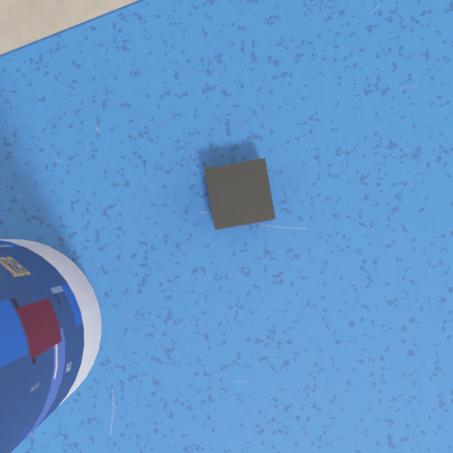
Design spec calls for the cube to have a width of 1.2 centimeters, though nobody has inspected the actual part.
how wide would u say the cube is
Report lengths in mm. 28
